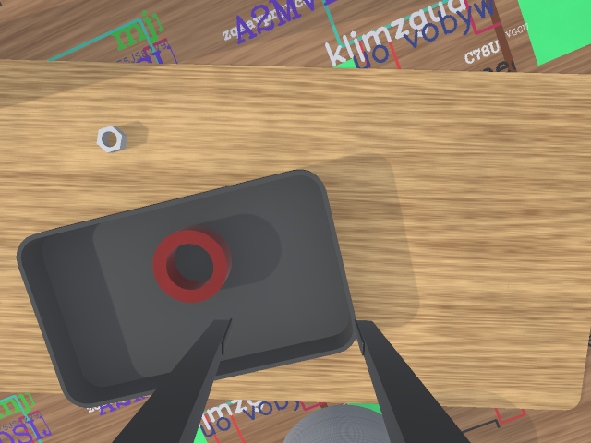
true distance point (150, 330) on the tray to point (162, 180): 112 millimetres
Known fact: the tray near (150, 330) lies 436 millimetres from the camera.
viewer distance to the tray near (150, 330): 436 millimetres
